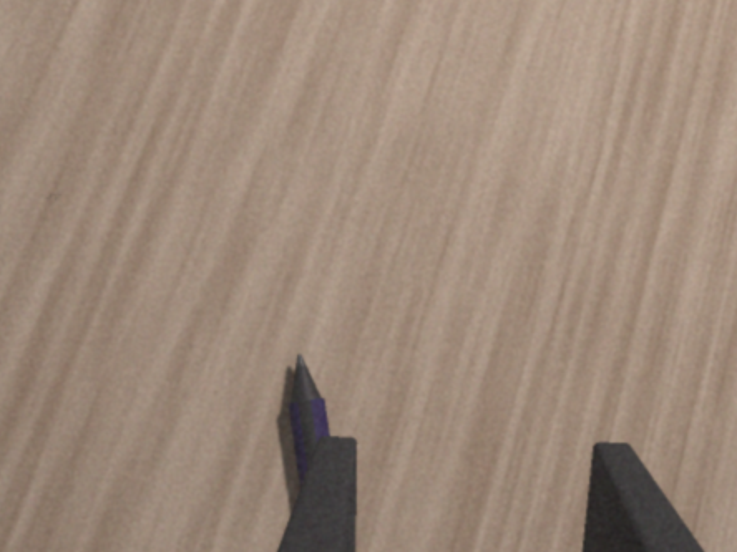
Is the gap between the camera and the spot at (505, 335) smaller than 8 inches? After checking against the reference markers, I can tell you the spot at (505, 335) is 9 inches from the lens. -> nope
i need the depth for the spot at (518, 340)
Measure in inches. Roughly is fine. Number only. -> 9
